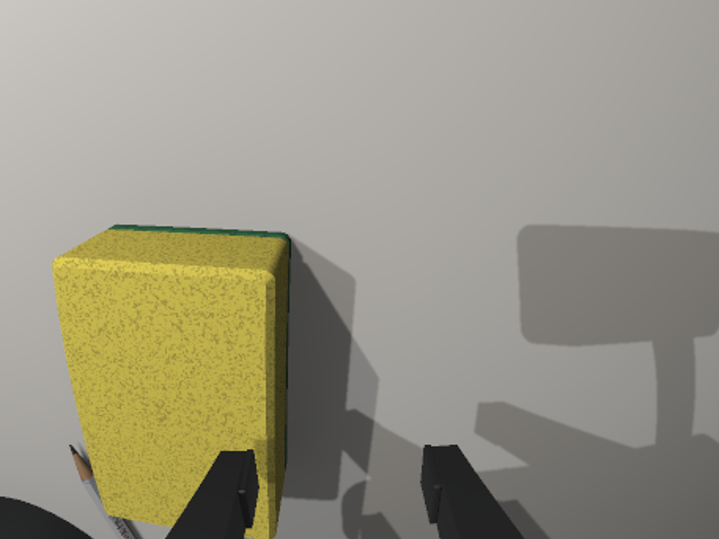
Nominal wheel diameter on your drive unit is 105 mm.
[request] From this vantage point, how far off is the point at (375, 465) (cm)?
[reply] 17.5
